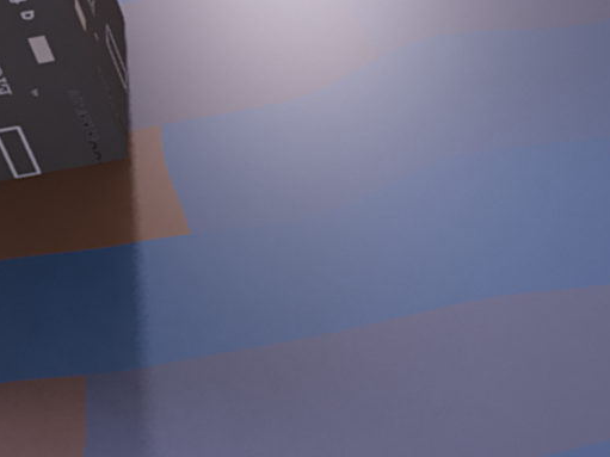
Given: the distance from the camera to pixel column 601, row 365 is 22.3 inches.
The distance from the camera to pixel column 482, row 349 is 22.7 inches.
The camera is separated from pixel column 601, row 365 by 22.3 inches.
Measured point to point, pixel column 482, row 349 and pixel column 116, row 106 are 5.1 inches apart.
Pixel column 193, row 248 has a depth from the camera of 24.1 inches.
